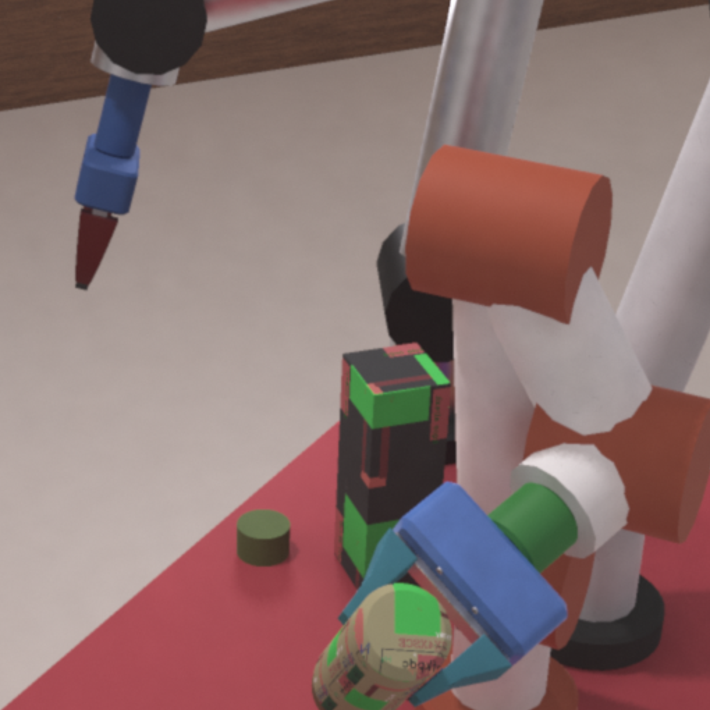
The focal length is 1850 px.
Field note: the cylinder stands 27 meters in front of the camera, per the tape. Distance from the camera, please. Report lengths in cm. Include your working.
27 meters can't be right, so I'll go by the picture.
Actual size ≈ 4.7 cm
Opposite edges: (237, 538), (288, 538)
Apparent size = 288 − 237 = 51 px
Depth = focal length × actual size / apparent size = 1850 × 4.7 / 51 = 170.5 cm
